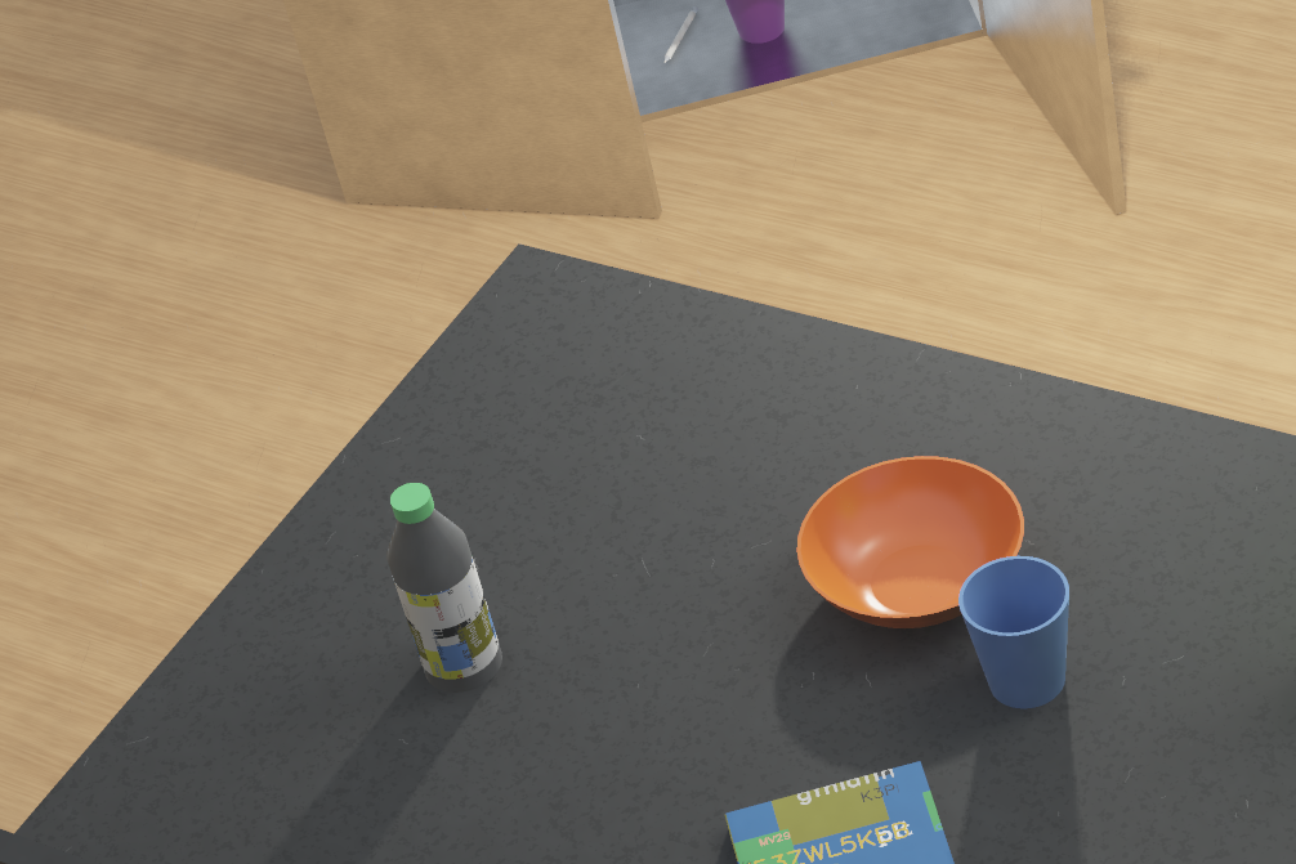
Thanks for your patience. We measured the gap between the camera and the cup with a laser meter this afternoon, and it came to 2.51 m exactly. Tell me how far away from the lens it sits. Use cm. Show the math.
Depth = 251.0 cm (from the question)
No estimate is needed, so the answer is 251.0 cm.
